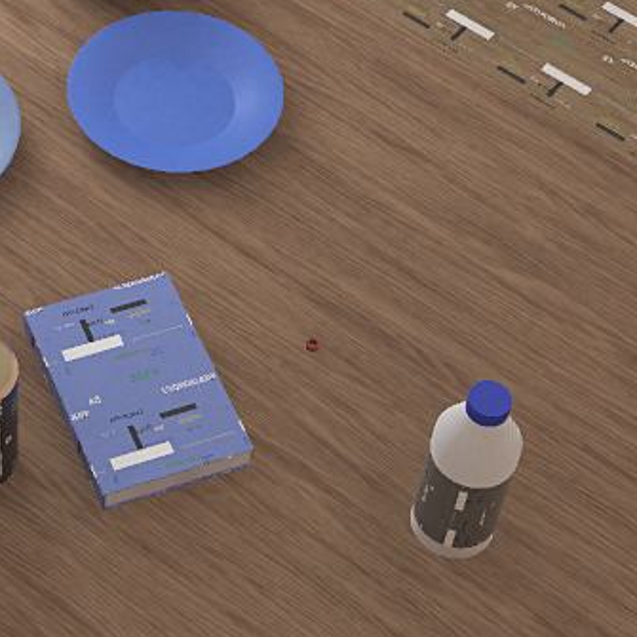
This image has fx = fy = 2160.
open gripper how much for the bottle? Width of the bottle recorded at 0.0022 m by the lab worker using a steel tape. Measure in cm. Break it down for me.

0.0022 m can't be right, so I'll go by the picture.
Distance from the camera ≈ 151.9 cm
Endpoints: (427, 455), (510, 482)
Apparent size = √((510 - 427)² + (482 - 455)²) = 87 px
True size = distance from the camera × apparent size / focal length = 151.9 × 87 / 2160 = 6.1 cm
